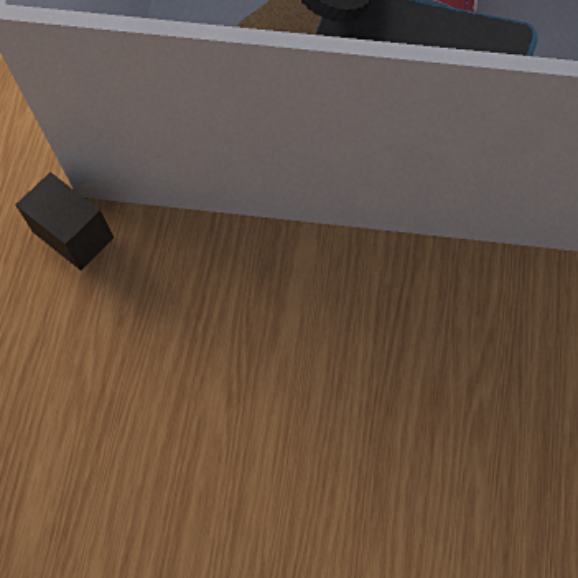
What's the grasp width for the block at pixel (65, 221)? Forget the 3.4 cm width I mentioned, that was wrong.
About 4 cm.
